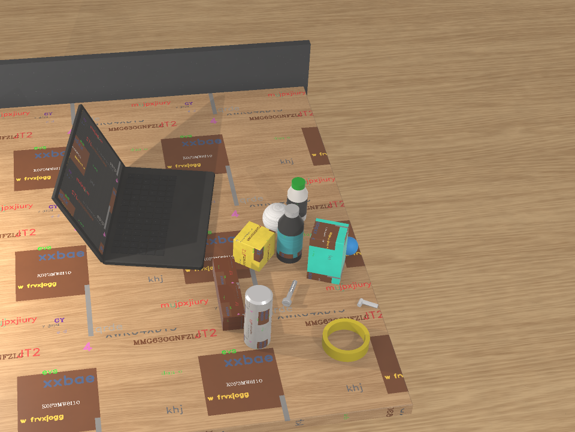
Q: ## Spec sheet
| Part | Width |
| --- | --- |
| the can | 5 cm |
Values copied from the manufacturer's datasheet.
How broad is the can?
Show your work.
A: True size ≈ 5.0 cm (from the question)
No estimate is needed, so the answer is 5.0 cm.
